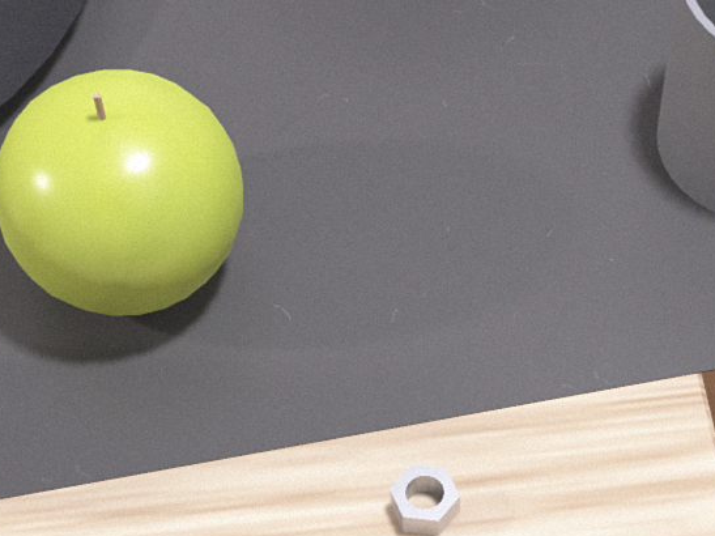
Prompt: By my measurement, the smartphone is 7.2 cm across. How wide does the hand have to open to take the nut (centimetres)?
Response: 2.1 centimetres

